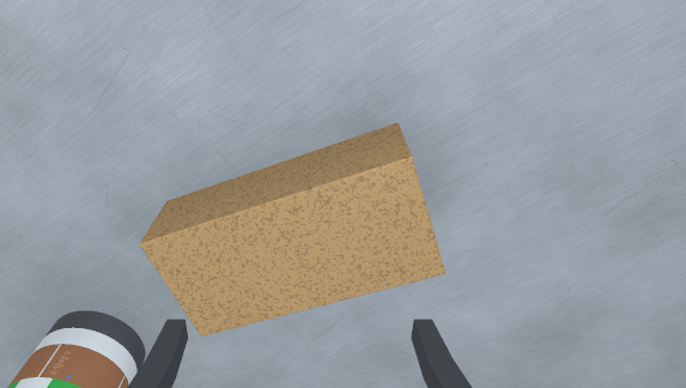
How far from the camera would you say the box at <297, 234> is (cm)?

19.3 centimetres

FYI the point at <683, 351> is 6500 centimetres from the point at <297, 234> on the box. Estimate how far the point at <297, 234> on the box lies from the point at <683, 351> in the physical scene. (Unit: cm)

Roughly 25.8 centimetres. The 6500 centimetres figure must have the wrong number or unit.

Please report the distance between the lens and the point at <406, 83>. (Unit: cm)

20.6 centimetres

